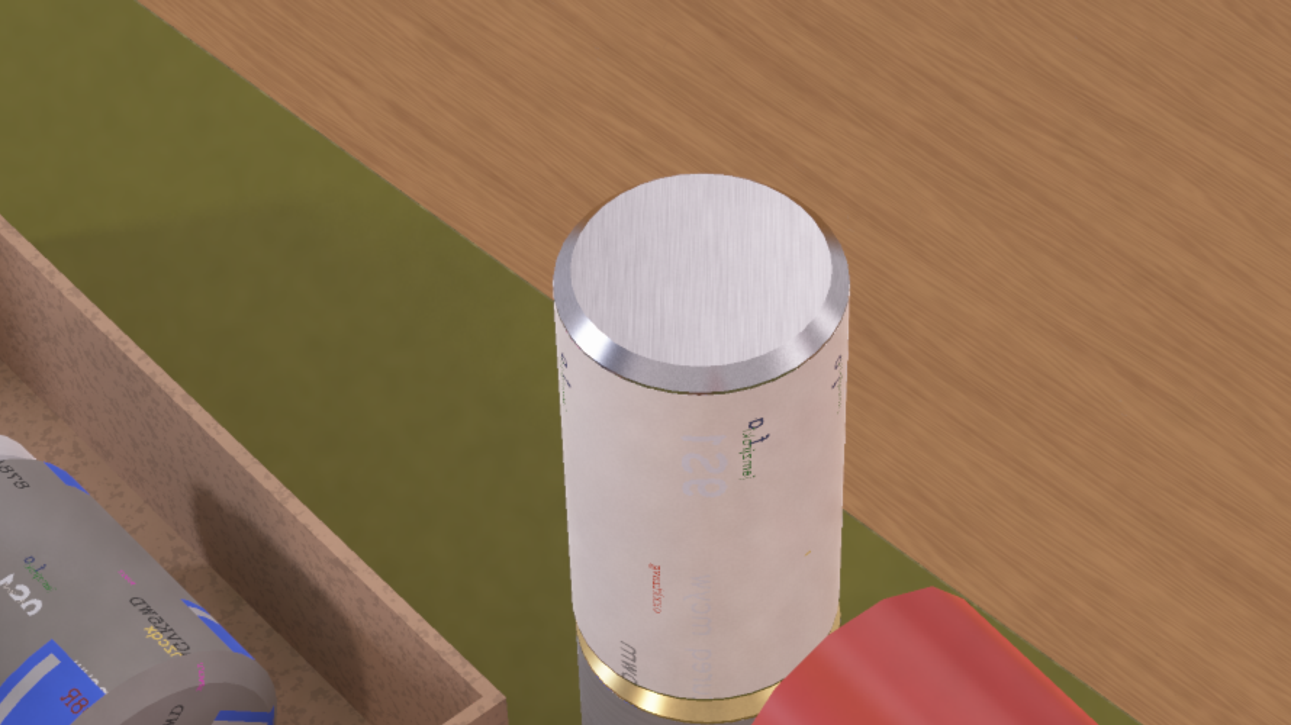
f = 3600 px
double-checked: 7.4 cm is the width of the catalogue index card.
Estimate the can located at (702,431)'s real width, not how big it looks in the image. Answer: about 6.4 cm
